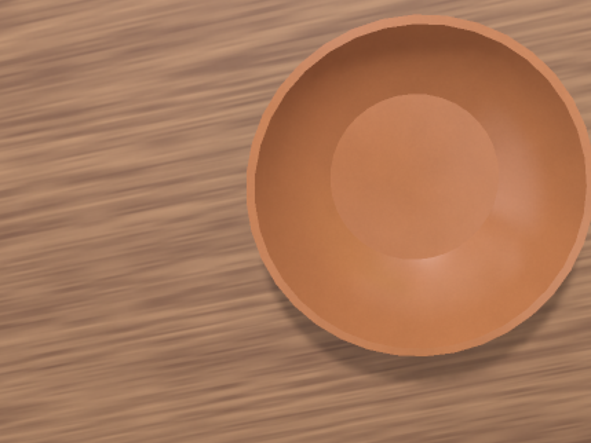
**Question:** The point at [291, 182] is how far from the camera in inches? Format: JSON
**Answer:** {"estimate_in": 11.3}

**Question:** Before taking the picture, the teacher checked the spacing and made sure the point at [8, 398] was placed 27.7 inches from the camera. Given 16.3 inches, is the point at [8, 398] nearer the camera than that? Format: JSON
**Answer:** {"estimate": false}

